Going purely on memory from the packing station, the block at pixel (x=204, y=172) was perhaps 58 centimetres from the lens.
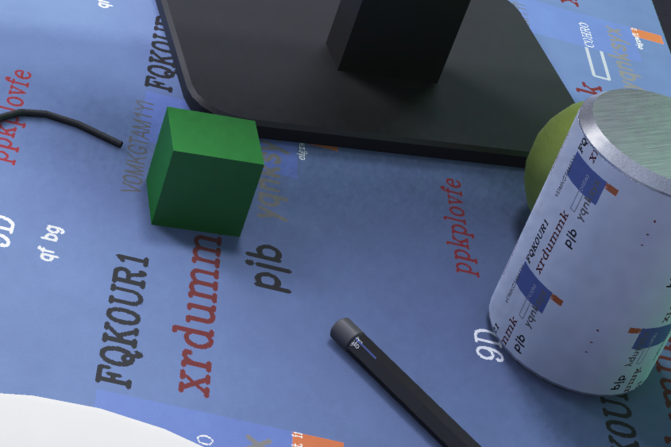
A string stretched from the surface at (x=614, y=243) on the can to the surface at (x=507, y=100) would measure 22.1 centimetres.
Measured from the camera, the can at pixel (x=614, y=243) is 61.7 centimetres away.
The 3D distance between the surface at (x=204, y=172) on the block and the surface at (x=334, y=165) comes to 10.5 centimetres.
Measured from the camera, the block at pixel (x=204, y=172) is 65.5 centimetres away.
